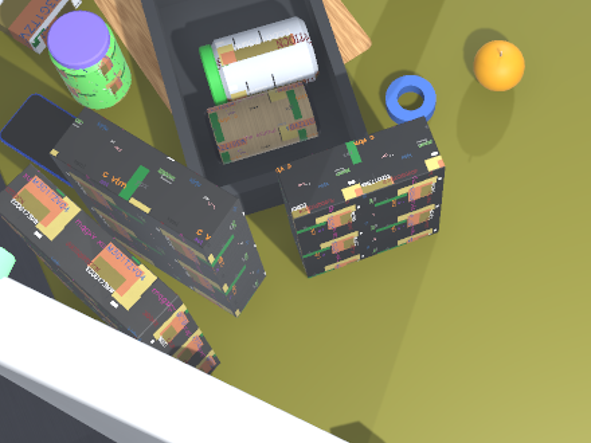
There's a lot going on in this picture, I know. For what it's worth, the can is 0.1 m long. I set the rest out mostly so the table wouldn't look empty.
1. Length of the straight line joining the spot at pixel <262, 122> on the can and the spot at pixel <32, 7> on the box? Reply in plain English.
0.28 m
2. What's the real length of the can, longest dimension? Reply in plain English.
The answer is 0.1 m.
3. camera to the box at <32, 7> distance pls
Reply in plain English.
Depth: 1.28 m.
